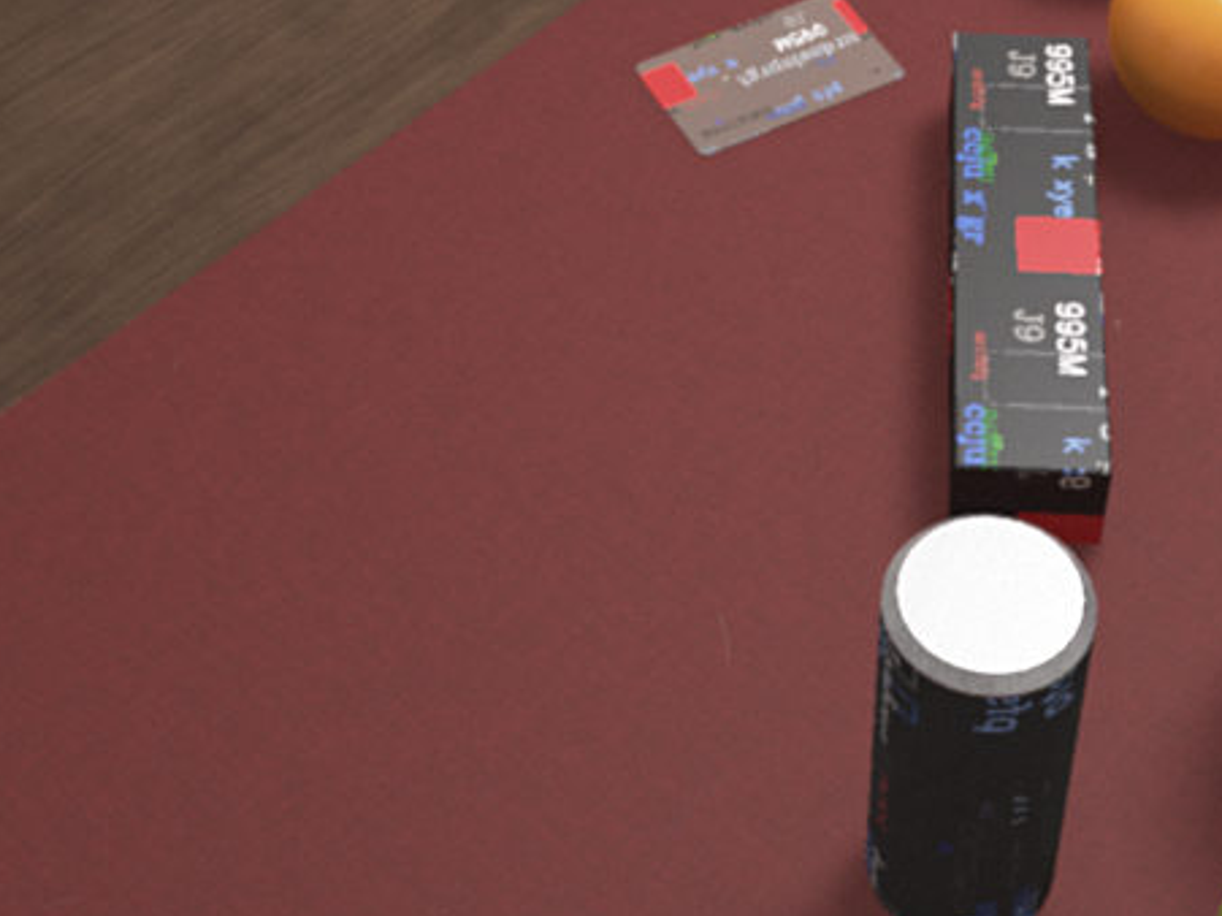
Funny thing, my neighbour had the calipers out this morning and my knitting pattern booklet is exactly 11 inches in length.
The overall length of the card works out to 3 inches.
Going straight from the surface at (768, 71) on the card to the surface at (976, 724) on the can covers 15 inches.
